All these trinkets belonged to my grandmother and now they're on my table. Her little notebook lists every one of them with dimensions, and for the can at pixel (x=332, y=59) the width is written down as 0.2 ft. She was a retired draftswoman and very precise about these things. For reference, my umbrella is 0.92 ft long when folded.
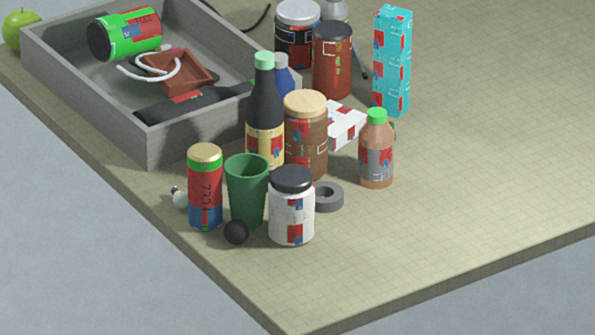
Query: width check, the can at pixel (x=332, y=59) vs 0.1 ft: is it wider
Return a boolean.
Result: True
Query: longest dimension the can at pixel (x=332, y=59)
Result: 0.4 ft
